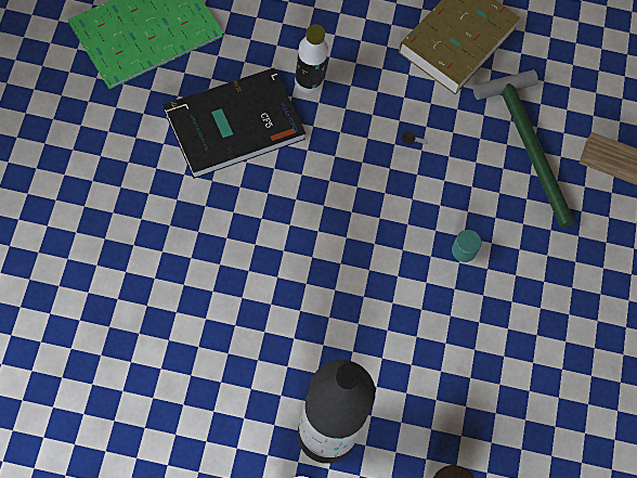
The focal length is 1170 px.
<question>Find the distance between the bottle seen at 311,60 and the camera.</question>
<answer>The depth is 1.9 m.</answer>
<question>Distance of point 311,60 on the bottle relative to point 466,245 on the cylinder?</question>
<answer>It comes to 0.39 m.</answer>
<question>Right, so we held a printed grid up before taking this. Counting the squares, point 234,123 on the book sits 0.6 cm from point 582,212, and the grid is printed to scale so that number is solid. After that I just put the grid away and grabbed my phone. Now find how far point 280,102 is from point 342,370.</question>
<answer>They're about 0.63 m apart.</answer>
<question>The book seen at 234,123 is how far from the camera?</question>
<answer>1.94 m, roughly.</answer>
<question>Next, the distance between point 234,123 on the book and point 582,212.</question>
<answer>Roughly 0.6 m. The 0.6 cm figure must have the wrong number or unit.</answer>
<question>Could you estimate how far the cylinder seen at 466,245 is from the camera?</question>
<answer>It's about 1.86 m away.</answer>
